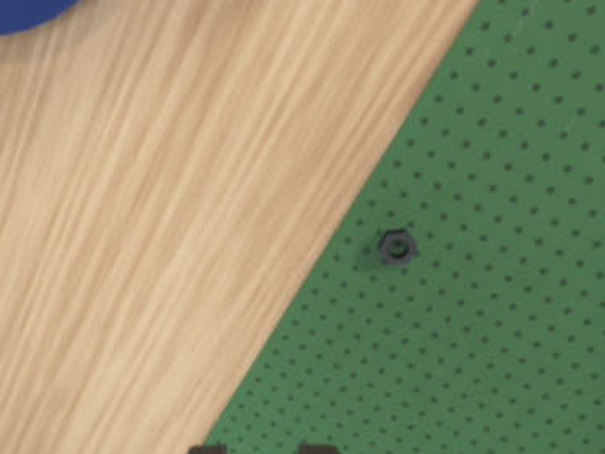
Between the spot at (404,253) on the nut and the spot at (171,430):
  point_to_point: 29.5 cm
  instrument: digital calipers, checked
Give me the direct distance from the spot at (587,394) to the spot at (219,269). 32.5 cm.
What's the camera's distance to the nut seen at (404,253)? 44.5 cm.
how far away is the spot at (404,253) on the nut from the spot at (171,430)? 29.5 cm.
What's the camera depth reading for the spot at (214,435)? 51 cm.
